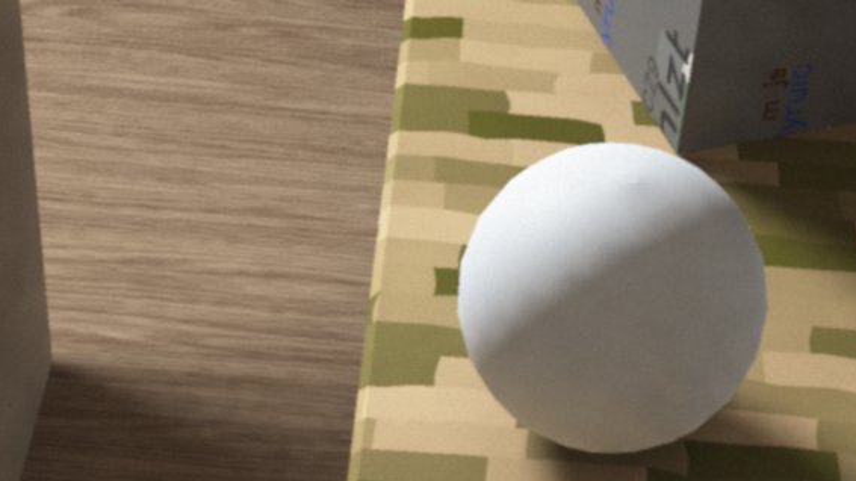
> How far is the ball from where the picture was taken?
377 mm
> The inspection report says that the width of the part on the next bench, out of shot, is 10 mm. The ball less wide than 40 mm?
no
